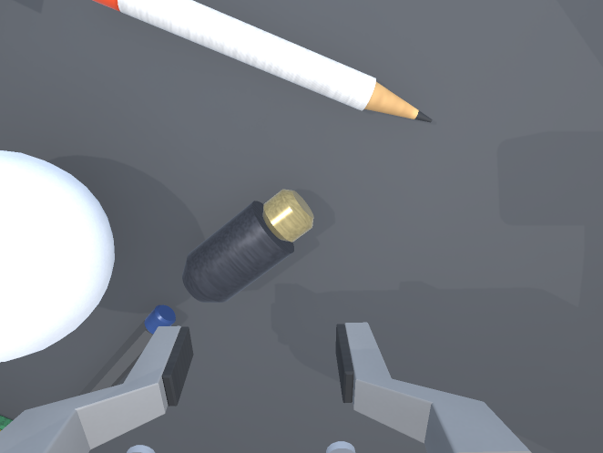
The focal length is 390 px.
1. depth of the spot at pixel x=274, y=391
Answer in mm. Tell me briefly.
Looks like 192 millimeters.
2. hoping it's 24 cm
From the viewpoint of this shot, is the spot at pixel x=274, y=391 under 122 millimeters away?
nope
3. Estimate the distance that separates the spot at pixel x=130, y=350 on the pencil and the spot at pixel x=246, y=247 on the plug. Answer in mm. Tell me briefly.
About 80 millimeters.
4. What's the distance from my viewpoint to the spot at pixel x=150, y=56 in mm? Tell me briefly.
I'd say 133 millimeters.
